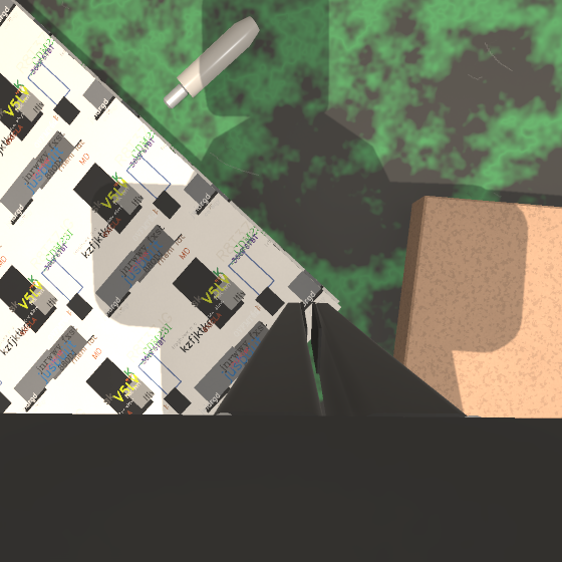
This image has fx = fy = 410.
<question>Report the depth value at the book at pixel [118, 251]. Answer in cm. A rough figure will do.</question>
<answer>17cm from the camera.</answer>
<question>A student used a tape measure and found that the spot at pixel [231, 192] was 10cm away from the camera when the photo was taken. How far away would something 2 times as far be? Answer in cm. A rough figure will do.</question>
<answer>That comes to 20cm.</answer>
